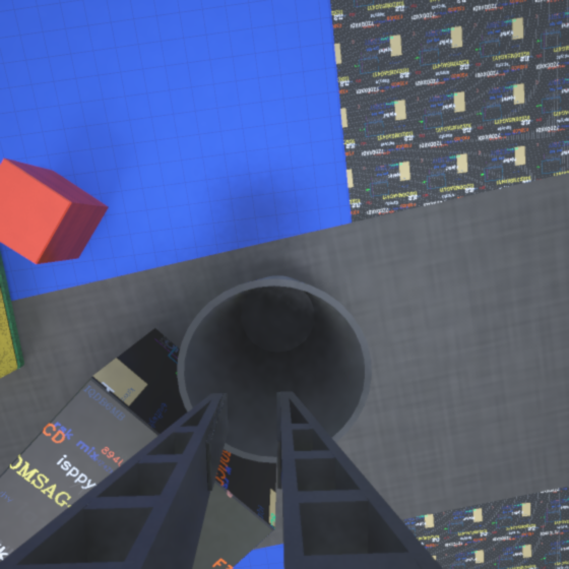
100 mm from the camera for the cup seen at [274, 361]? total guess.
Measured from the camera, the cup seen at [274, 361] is 240 mm away.
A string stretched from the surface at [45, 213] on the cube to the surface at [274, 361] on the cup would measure 168 mm.
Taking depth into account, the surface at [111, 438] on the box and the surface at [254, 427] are 73 mm apart.
